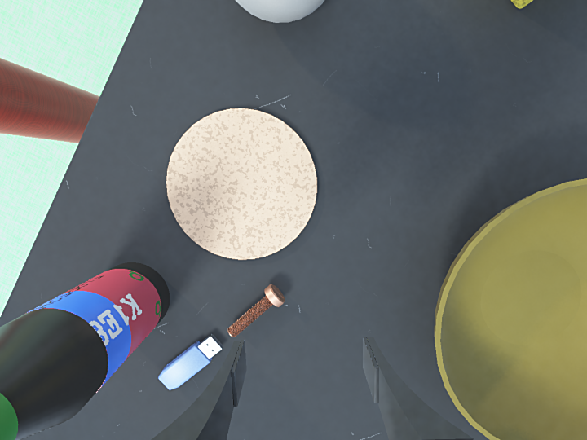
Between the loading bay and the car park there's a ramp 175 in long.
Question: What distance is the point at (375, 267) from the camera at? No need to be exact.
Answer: 9 in

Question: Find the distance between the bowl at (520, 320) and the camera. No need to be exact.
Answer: 9 in

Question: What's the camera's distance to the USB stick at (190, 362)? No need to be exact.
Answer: 9 in

